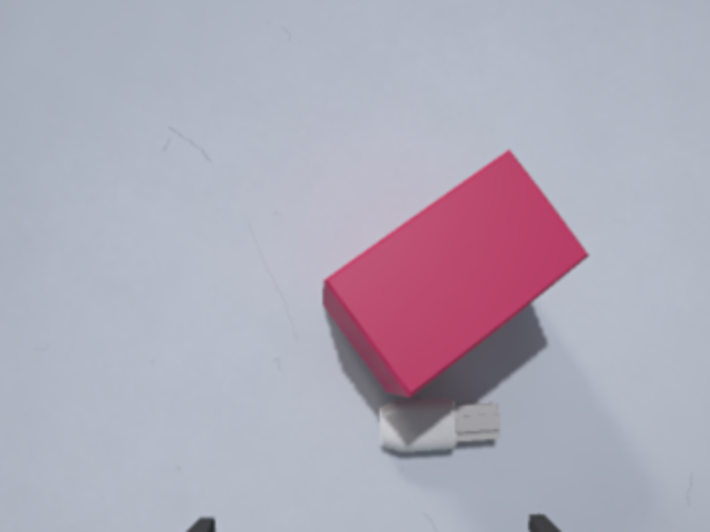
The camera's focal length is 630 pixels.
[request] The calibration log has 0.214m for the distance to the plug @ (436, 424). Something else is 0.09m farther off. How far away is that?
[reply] 0.304m
